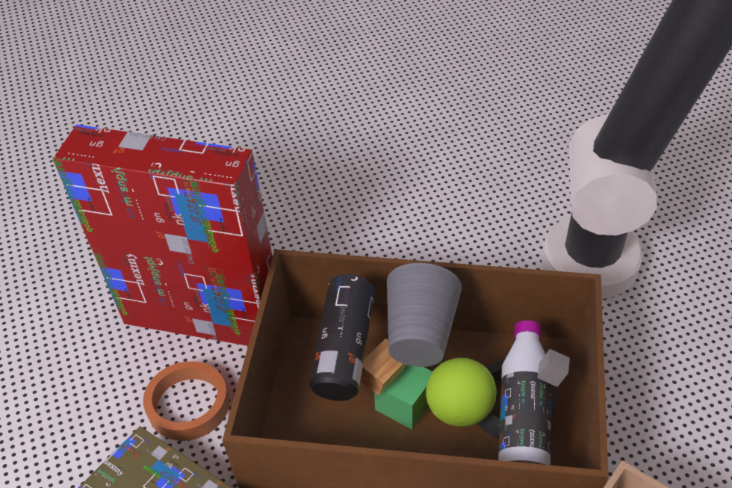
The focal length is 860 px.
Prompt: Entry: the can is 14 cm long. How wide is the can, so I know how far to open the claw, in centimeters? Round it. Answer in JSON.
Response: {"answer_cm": 5}

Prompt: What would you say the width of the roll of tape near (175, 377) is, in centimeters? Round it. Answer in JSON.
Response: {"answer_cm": 10}

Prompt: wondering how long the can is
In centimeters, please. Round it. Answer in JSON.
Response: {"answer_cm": 14}

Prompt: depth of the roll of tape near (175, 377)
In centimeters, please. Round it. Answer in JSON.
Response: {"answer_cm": 103}

